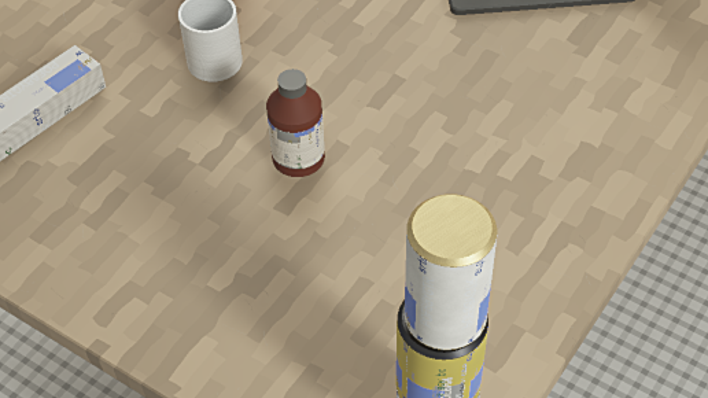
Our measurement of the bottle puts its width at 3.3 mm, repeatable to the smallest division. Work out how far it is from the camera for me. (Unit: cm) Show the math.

3.3 mm can't be right, so I'll go by the picture.
True size ≈ 5.7 cm
Opposite edges: (267, 124), (321, 121)
Apparent size = √((321 - 267)² + (124 - 121)²) = 54 px
Focal length ≈ 1230 px
Distance from the camera = focal length · true size / apparent size = 1230 · 5.7 / 54 = 129.8 cm
